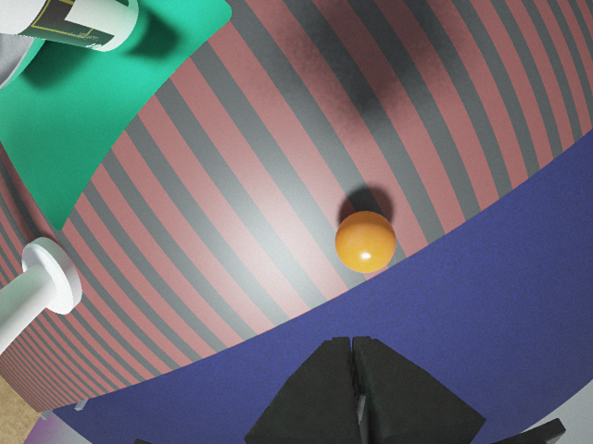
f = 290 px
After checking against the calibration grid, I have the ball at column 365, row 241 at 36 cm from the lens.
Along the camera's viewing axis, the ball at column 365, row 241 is 36 cm out.
